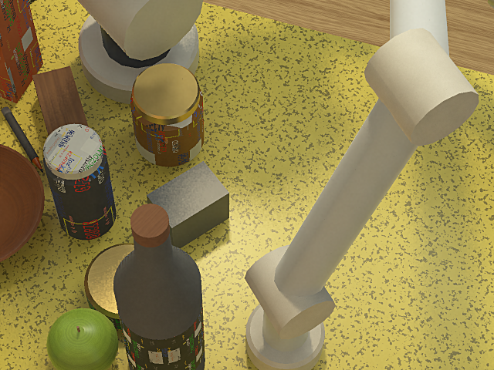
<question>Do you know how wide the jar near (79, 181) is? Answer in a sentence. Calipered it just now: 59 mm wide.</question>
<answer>Width-wise, the jar near (79, 181) comes in at 59 mm.</answer>
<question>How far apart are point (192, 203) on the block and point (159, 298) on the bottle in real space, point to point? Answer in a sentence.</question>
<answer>Point (192, 203) on the block and point (159, 298) on the bottle are 234 mm apart.</answer>
